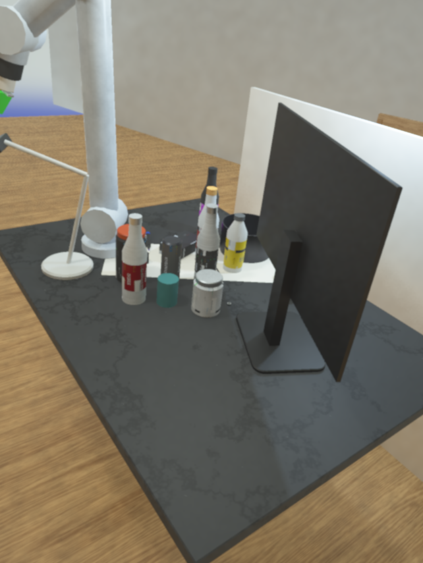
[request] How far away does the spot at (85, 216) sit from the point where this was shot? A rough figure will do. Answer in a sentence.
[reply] The depth at the spot at (85, 216) is 1.3 meters.
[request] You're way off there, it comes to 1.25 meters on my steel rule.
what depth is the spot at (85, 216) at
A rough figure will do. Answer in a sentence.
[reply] The range from the camera to the spot at (85, 216) is 1.25 meters.
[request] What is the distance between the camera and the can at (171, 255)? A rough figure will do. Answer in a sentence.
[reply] The camera is separated from the can at (171, 255) by 1.16 meters.
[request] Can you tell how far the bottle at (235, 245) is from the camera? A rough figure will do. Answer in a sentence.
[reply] The range from the camera to the bottle at (235, 245) is 1.26 meters.
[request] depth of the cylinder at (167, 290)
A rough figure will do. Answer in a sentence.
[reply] The distance from the camera to the cylinder at (167, 290) is 1.1 meters.
